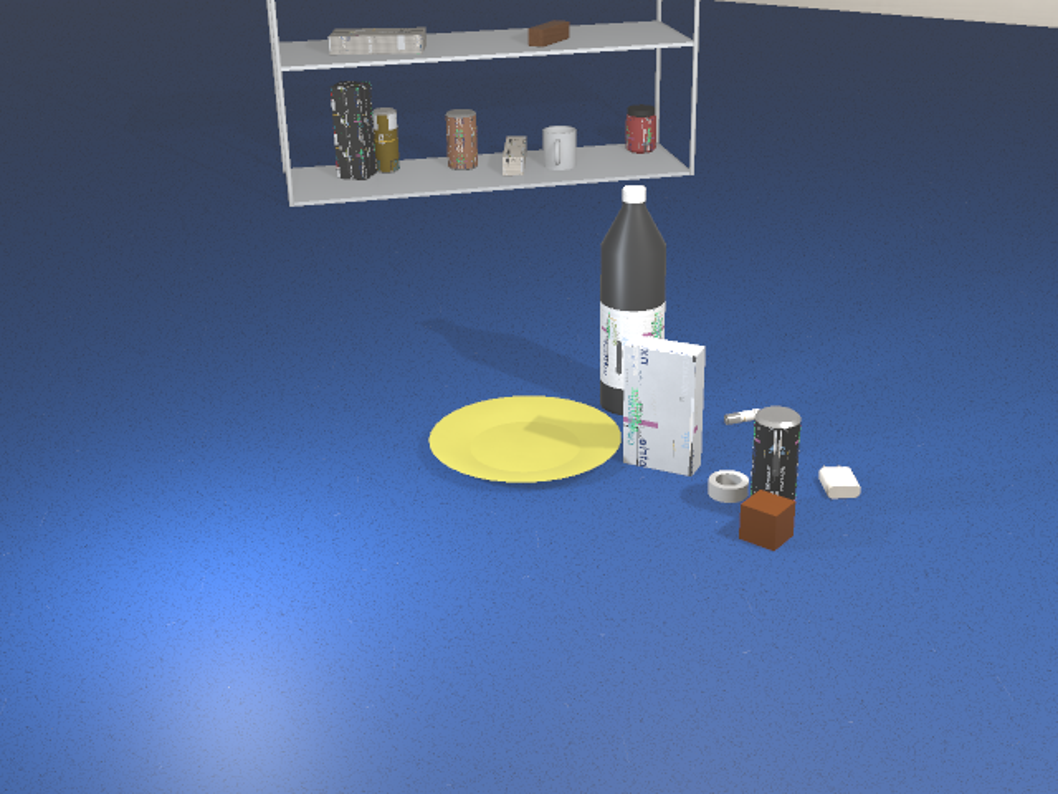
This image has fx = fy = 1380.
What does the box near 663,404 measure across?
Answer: Around 0.3 feet
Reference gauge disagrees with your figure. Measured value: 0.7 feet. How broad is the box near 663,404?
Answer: 0.7 feet
